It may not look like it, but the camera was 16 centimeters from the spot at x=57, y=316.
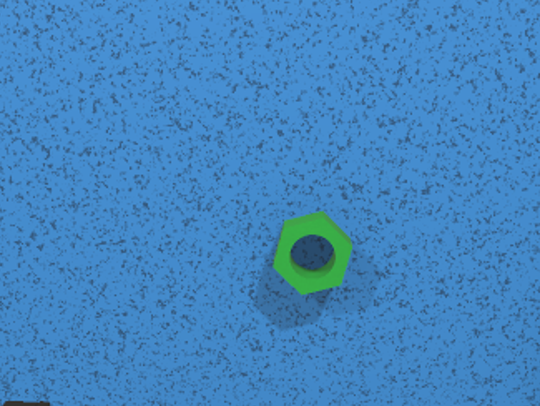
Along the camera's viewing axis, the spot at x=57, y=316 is 16 centimeters out.
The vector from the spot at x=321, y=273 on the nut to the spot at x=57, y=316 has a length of 5.7 centimeters.
